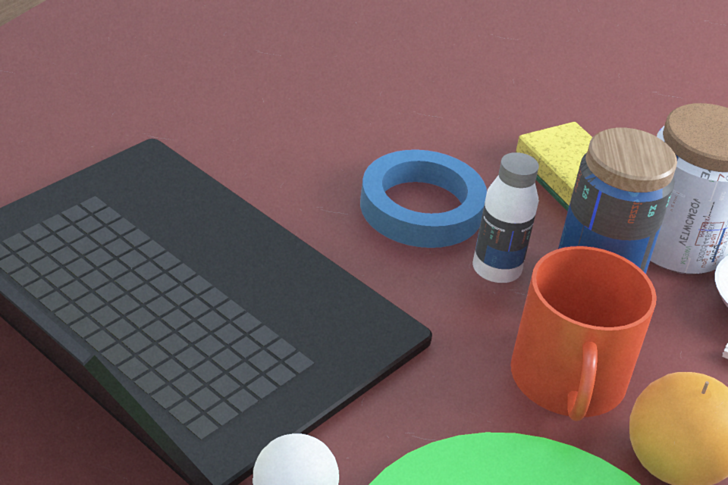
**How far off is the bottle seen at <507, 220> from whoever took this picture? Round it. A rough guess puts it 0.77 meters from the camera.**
0.98 meters

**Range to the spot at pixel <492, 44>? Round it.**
1.32 meters

